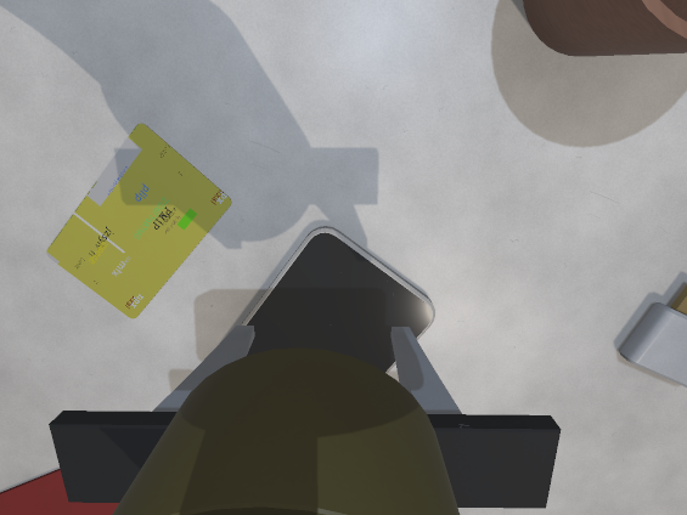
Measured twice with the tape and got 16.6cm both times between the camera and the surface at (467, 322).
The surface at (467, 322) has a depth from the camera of 16.6cm.
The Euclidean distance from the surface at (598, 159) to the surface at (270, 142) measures 11.5cm.
